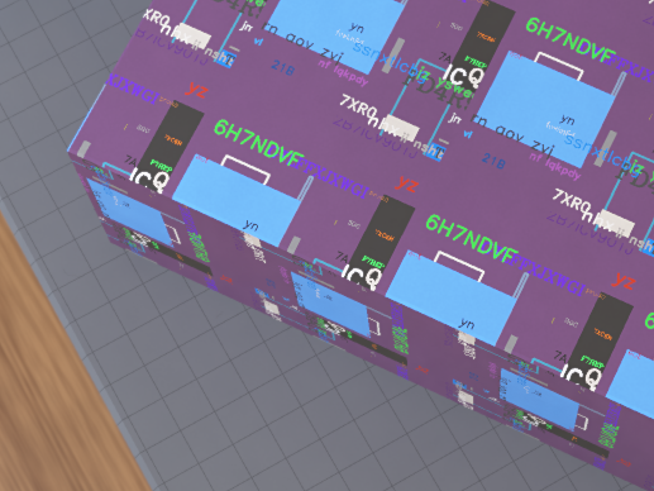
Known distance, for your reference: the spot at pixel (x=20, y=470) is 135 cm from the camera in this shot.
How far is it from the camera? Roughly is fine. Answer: The depth is 135 cm.
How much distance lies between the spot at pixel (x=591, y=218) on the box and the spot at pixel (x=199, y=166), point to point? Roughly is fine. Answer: 10 cm
